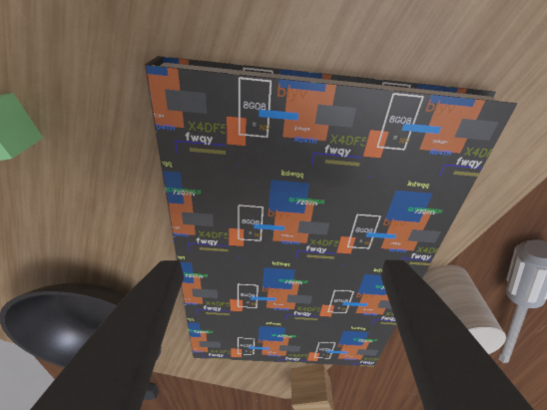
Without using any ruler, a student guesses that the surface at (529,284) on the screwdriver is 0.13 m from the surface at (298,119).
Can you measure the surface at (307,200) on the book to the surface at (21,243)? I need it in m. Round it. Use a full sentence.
The distance from the surface at (307,200) on the book to the surface at (21,243) is 0.18 m.
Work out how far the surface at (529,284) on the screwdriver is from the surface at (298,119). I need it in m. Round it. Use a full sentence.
The surface at (529,284) on the screwdriver and the surface at (298,119) are 0.17 m apart.
